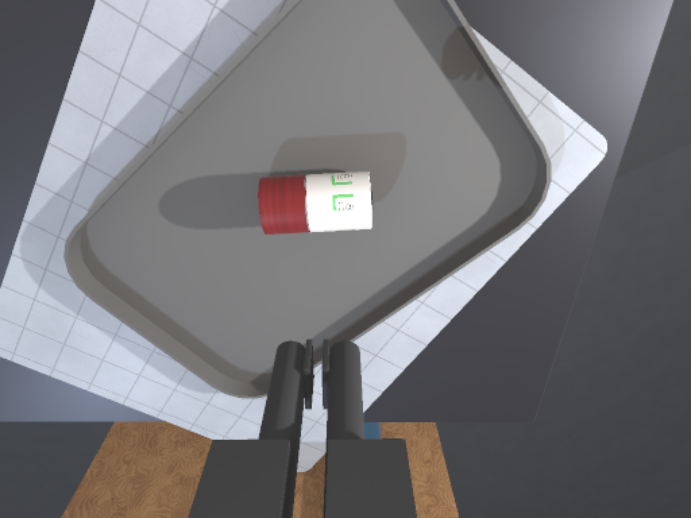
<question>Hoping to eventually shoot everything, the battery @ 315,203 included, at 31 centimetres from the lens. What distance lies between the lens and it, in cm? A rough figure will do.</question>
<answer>23 centimetres from the camera.</answer>
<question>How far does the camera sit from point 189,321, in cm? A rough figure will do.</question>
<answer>Depth: 31 centimetres.</answer>
